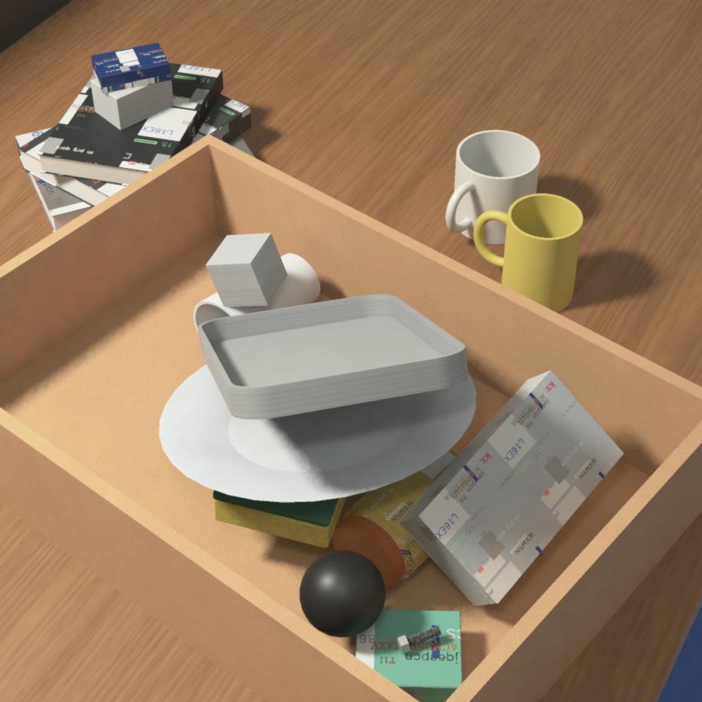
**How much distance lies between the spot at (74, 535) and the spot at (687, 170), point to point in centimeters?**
82

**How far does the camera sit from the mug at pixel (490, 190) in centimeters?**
147

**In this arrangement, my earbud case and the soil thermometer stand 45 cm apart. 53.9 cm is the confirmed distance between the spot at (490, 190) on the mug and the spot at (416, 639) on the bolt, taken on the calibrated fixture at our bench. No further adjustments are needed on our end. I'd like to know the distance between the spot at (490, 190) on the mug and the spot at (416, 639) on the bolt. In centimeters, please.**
53.9

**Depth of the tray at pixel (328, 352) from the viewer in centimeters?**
118.7

